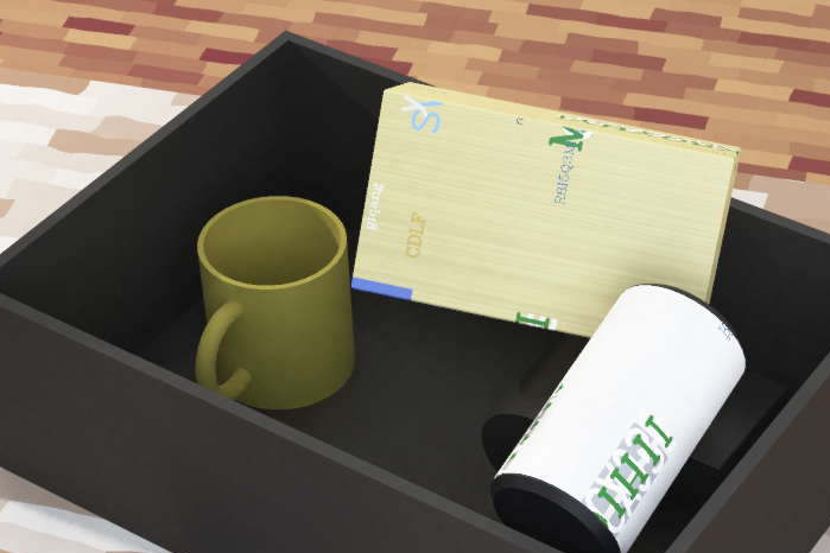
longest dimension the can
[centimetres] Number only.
12.9

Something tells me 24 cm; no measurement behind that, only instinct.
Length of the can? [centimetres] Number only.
12.9

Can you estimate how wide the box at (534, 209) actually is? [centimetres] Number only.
10

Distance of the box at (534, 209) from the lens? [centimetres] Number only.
106.7

